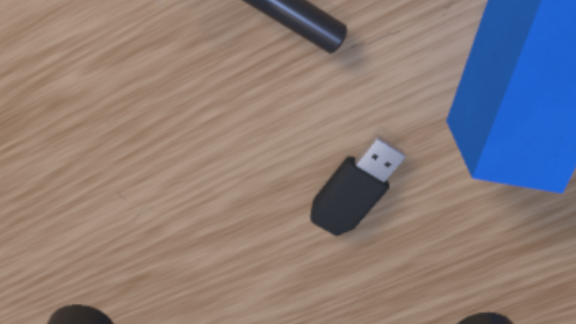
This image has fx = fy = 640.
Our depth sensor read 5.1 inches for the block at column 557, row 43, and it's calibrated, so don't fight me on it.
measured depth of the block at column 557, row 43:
5.1 inches.
